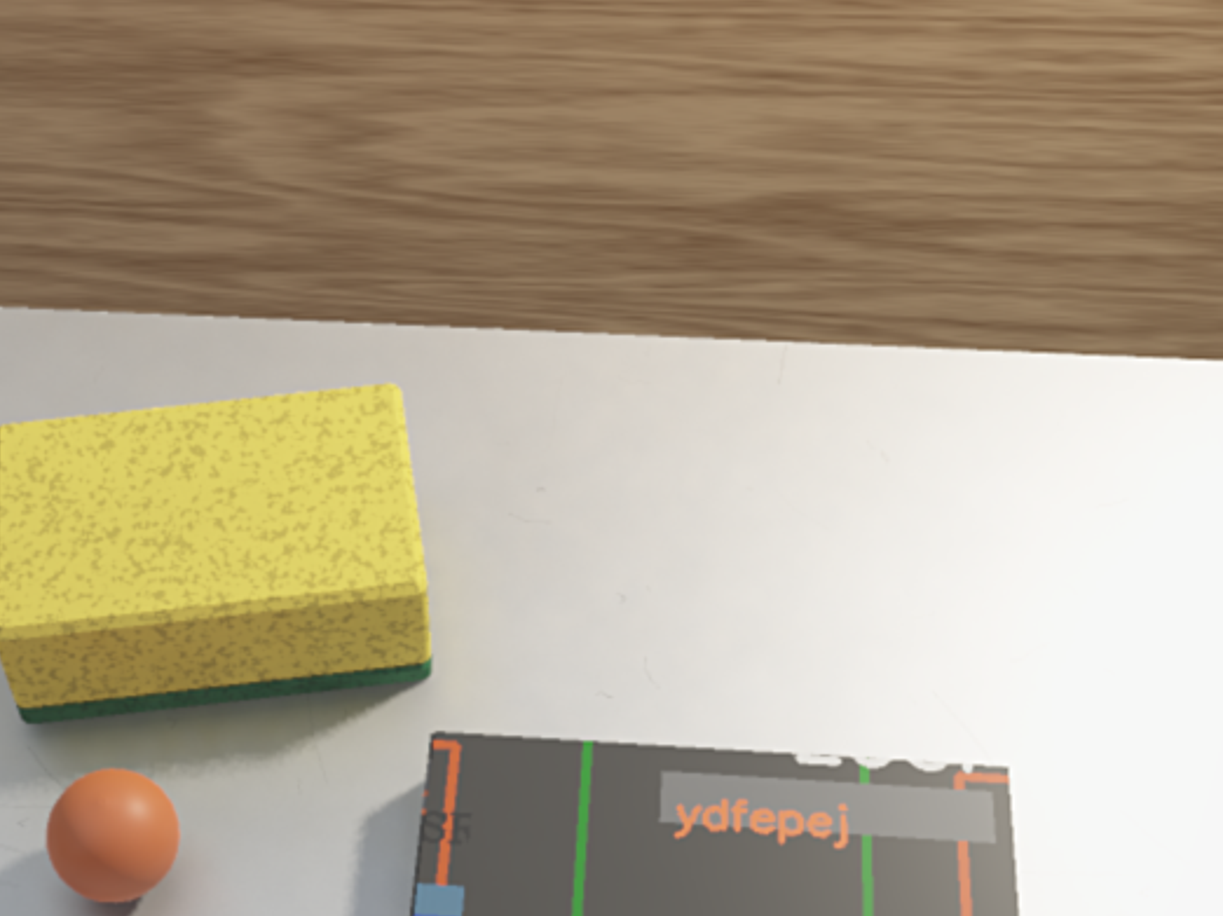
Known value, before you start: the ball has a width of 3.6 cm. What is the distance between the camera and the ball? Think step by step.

Physical size ≈ 3.6 cm (from the question)
Edge pixels: (45, 835), (179, 835)
Apparent size = 179 - 45 = 134 px
Focal length ≈ 2150 px
Depth = focal length · physical size / apparent size = 2150 · 3.6 / 134 = 57.8 cm
